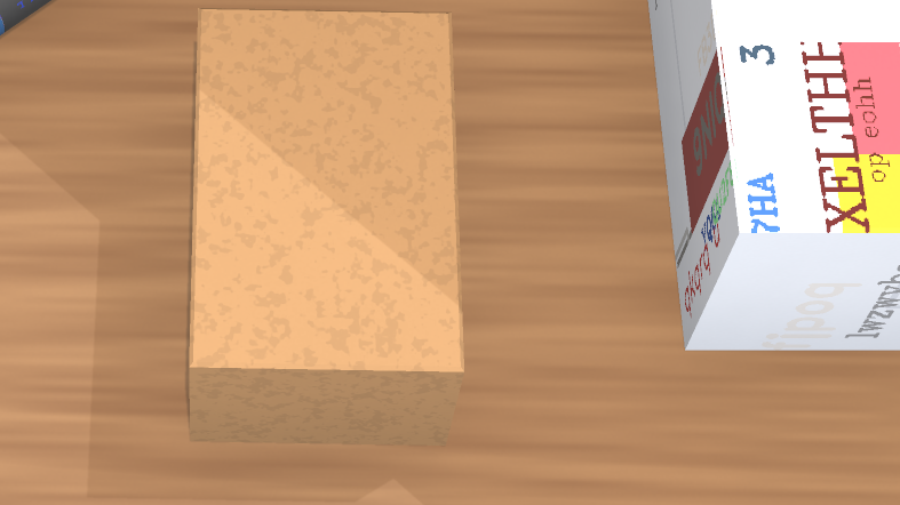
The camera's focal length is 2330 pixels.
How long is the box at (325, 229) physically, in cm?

Roughly 9.3 cm.

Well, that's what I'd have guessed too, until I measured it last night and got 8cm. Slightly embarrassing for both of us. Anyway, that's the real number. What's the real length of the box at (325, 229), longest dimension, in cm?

8 cm end to end.

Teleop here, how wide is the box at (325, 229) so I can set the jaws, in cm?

4.7 cm wide.

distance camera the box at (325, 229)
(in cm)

The depth is 41.3 cm.

